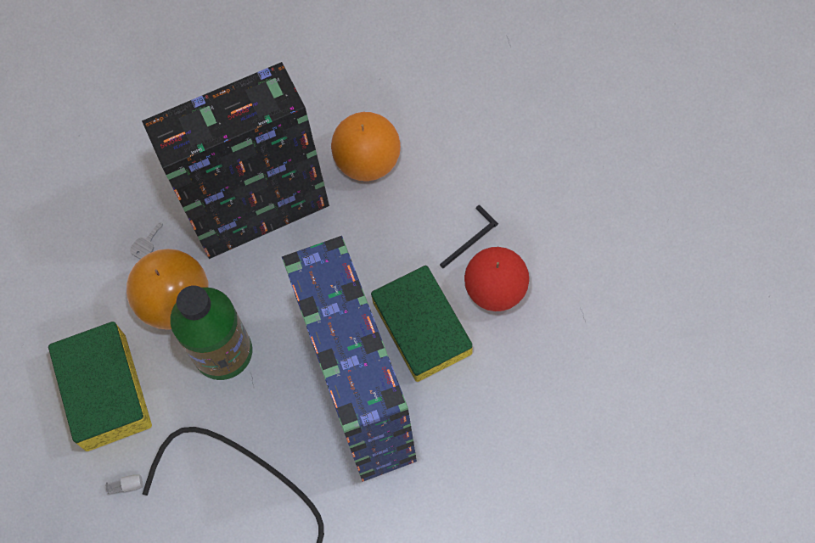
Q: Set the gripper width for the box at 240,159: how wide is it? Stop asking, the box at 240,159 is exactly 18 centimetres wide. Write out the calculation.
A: True span ≈ 18.0 cm (from the question)
There's nothing to calculate: the width is 18.0 cm.
